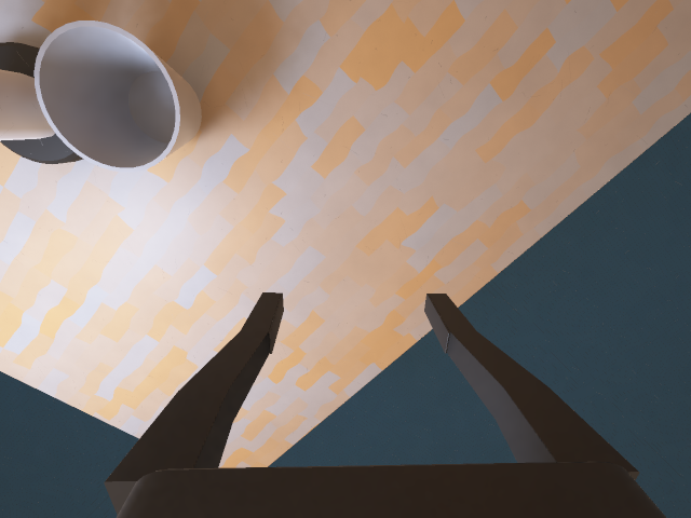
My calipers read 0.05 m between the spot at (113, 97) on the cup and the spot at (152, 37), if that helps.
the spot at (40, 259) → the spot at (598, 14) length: 0.486 m
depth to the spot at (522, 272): 1.167 m
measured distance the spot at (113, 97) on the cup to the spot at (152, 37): 0.05 m
